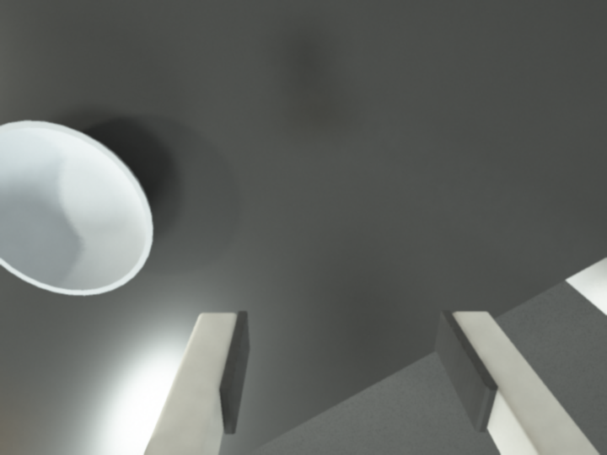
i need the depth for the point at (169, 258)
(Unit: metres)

about 0.224 meters

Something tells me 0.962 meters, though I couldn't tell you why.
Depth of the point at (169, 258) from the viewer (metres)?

about 0.224 meters

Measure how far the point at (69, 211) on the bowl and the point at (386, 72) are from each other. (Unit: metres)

about 0.185 meters

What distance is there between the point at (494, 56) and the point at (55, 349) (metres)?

about 0.318 meters

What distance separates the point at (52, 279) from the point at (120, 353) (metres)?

about 0.078 meters

